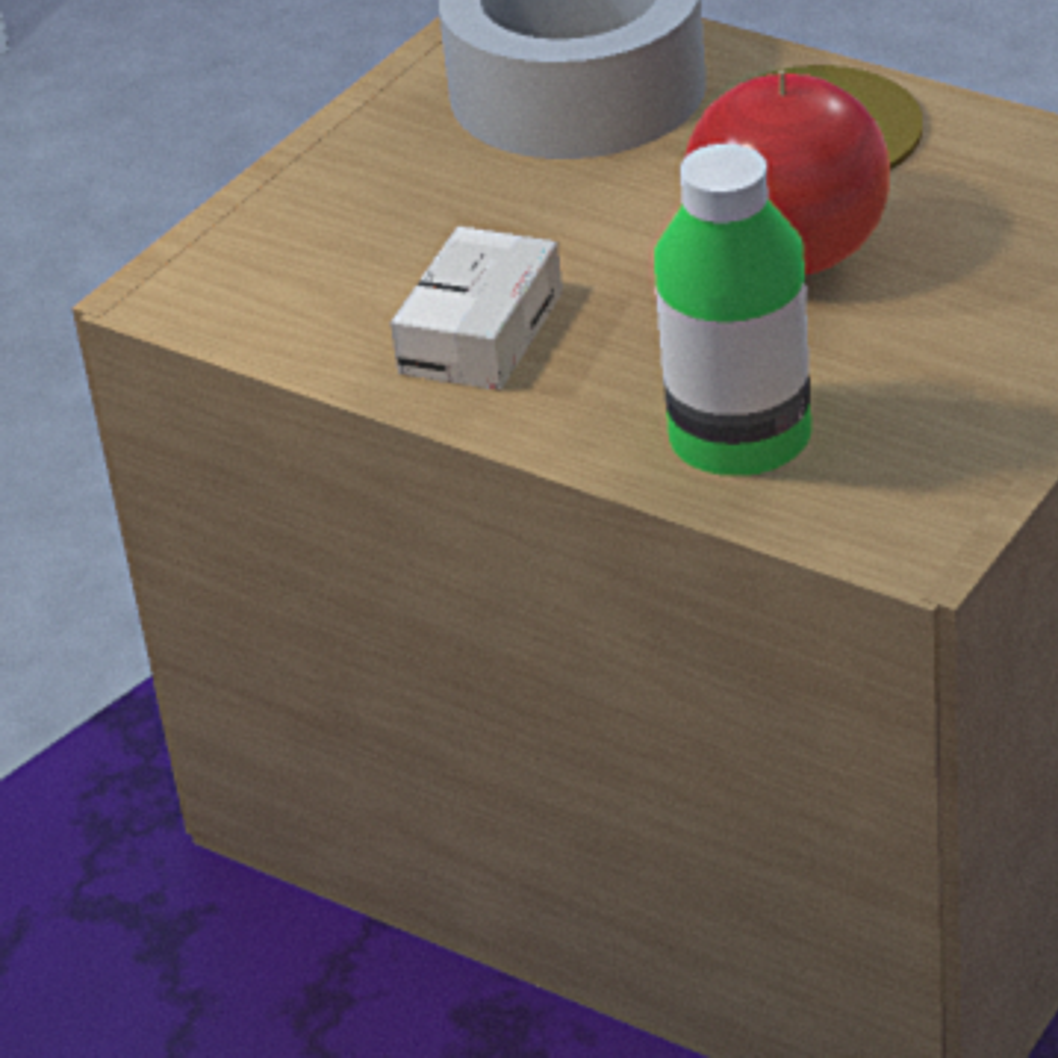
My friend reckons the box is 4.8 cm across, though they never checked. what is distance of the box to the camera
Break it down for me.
Real size ≈ 4.8 cm
Edges: (425, 274), (529, 341)
Size in pixels = √((529 - 425)² + (341 - 274)²) = 124 px
Focal length ≈ 3190 px
Depth = focal length × real size / size in pixels = 3190 × 4.8 / 124 = 123.5 cm
